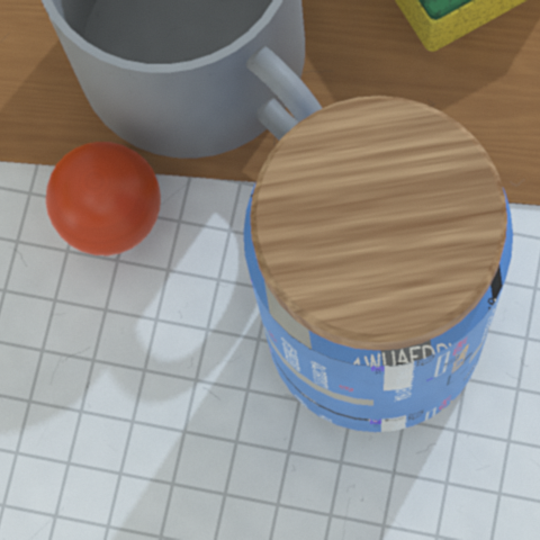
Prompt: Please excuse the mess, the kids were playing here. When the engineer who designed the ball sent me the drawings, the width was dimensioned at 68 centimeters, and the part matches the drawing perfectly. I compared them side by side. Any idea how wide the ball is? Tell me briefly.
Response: 68 centimeters can't be right. It looks like about 4.1 centimeters.

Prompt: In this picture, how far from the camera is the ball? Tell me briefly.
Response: Looks like 58.5 centimeters.

